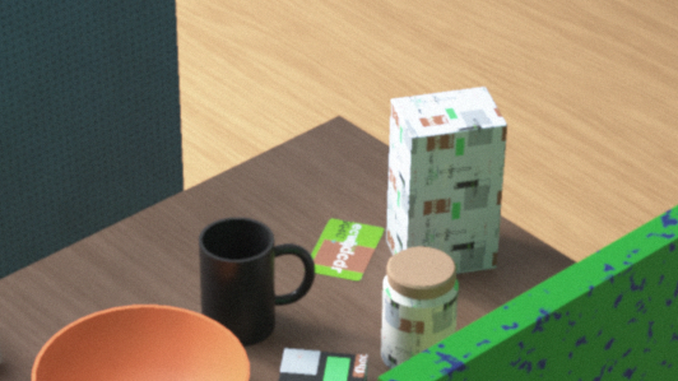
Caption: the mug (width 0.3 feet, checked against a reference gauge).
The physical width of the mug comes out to 0.3 feet.
